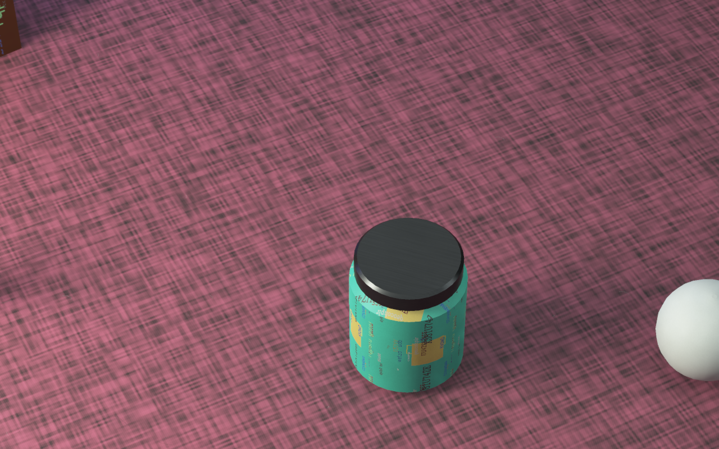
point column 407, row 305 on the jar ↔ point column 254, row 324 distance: 14.8 centimetres
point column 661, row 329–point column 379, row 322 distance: 18.6 centimetres
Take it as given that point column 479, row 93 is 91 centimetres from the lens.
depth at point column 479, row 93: 91 centimetres
